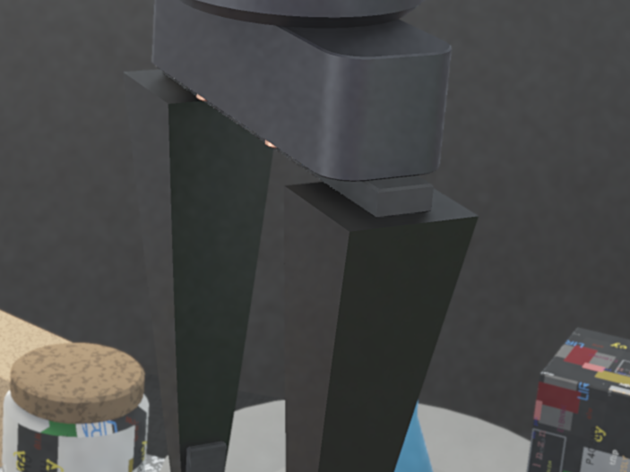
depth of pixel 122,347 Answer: 149.3 cm
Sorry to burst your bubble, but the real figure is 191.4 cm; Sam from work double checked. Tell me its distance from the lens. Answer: 191.4 cm
